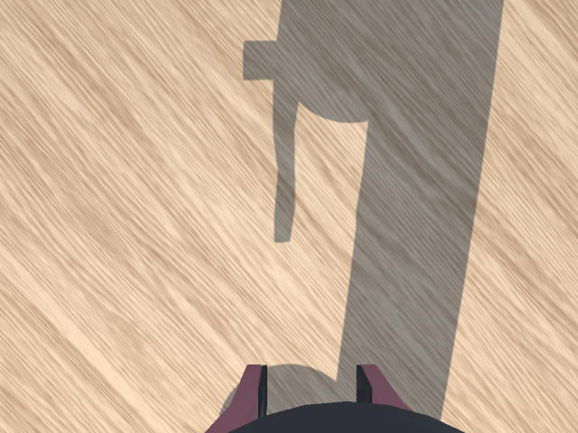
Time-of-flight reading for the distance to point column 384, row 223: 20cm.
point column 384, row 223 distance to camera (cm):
20
